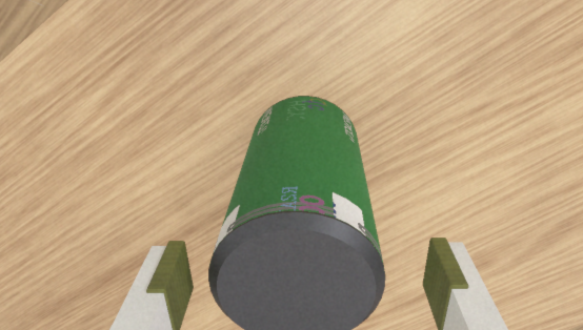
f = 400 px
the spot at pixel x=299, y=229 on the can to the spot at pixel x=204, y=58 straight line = 0.138 m
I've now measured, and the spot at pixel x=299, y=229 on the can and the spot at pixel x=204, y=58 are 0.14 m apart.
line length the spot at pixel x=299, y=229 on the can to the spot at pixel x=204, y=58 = 0.14 m
